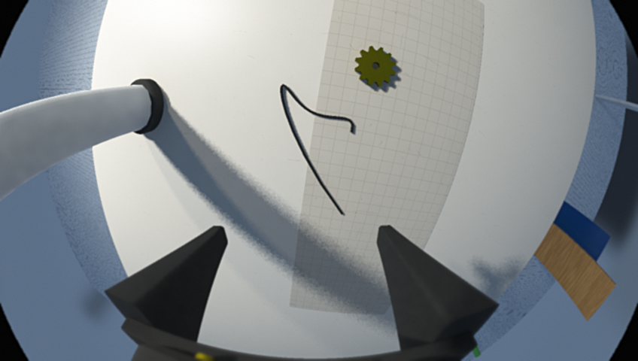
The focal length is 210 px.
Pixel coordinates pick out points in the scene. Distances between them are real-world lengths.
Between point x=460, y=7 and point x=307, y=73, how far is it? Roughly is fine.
24 cm
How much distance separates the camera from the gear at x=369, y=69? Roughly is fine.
22 cm
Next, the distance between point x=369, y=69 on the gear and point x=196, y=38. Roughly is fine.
24 cm
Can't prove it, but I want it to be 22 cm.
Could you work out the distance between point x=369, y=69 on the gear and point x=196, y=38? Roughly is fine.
24 cm
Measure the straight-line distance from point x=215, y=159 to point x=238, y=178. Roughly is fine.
5 cm
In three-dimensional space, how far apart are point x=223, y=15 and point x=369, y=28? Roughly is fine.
19 cm
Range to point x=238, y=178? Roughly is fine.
29 cm
